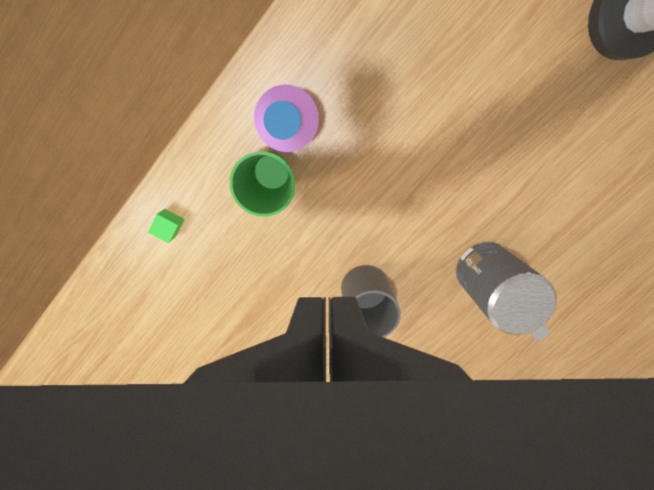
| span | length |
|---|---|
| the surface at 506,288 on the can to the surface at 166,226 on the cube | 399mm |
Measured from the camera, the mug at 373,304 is 543mm away.
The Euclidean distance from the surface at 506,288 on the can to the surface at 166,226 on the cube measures 399mm.
